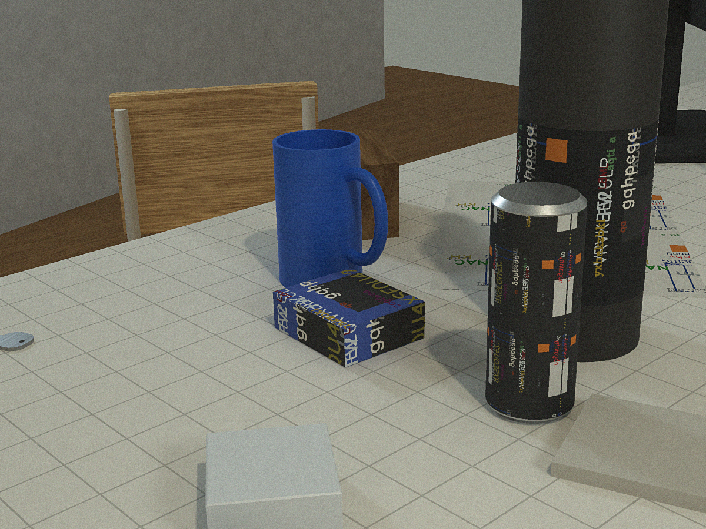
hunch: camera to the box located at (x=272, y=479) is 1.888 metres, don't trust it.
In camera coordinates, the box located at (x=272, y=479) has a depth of 0.495 metres.
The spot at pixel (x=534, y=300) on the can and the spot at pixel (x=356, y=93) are 5.278 metres apart.
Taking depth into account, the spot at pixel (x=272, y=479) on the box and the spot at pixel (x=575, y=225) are 0.212 metres apart.
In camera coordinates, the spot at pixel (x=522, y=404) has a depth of 0.586 metres.
